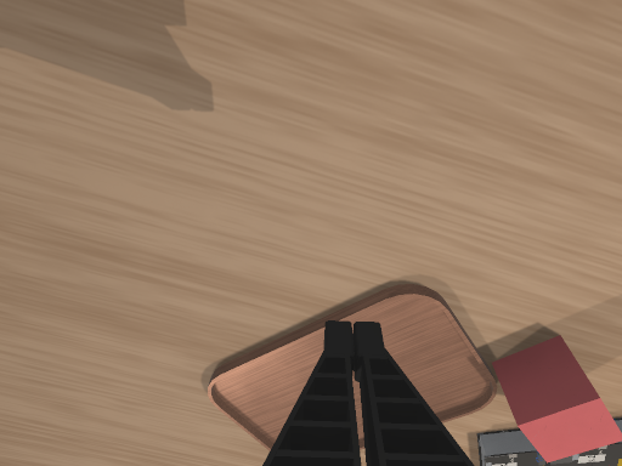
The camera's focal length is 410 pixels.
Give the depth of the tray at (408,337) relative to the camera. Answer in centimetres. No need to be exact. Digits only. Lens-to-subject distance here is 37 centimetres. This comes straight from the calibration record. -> 37
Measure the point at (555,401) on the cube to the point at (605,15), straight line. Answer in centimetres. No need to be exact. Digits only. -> 28
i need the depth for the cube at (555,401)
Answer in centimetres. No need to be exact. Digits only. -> 33
